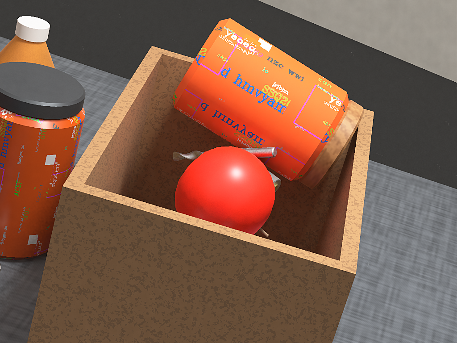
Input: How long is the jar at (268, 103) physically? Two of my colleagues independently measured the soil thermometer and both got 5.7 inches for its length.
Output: That's around 5.4 inches.
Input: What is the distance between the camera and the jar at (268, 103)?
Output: Depth: 40.2 inches.
